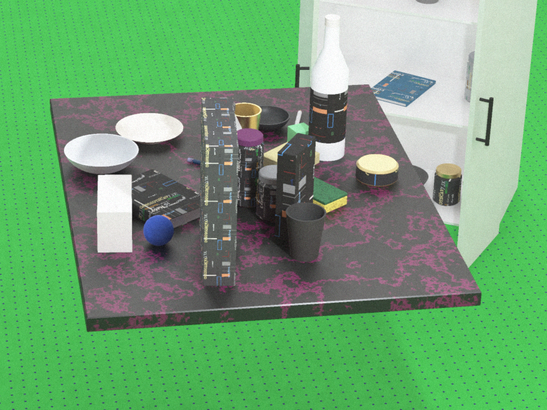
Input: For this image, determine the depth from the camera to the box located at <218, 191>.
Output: About 3.18 m.
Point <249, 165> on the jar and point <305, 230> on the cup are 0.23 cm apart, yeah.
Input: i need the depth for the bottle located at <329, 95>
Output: About 3.66 m.
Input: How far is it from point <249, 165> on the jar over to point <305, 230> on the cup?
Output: 0.23 cm can't be right. It looks like about 0.23 m.
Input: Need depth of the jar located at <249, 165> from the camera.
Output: About 3.49 m.
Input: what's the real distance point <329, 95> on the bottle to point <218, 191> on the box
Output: About 0.56 m.
